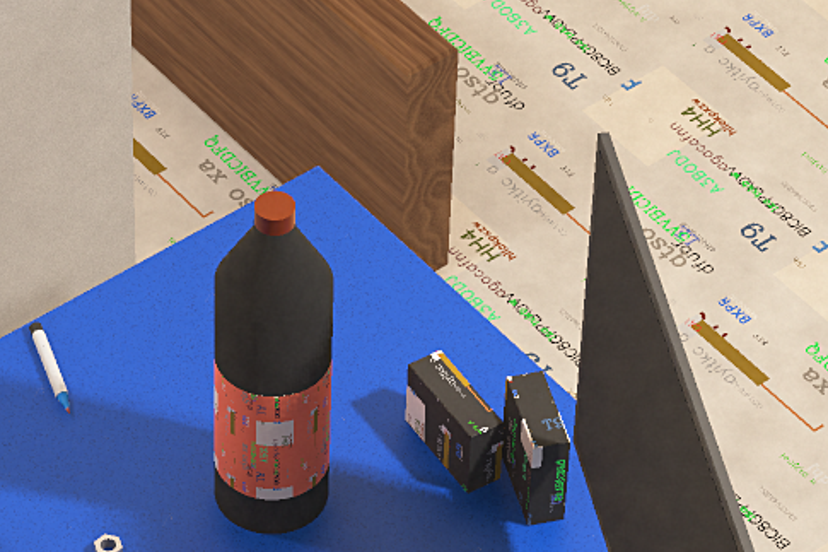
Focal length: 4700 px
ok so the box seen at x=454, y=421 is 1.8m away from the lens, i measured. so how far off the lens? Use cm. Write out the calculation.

Depth = 180.0 cm (your figure)
No estimate is needed, so the answer is 180.0 cm.
